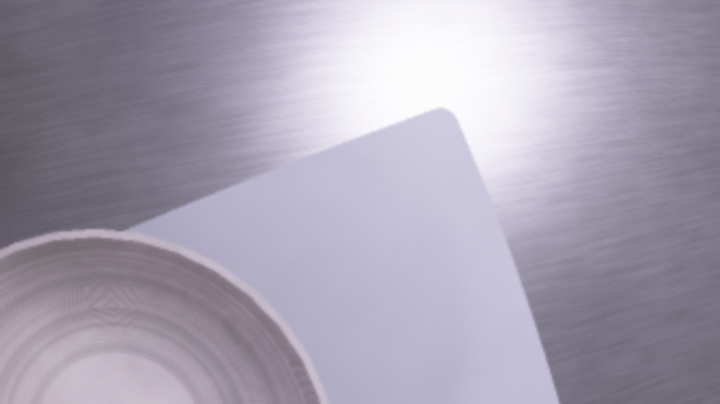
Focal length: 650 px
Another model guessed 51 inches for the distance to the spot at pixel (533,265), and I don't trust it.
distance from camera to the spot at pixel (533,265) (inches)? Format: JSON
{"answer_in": 13.1}

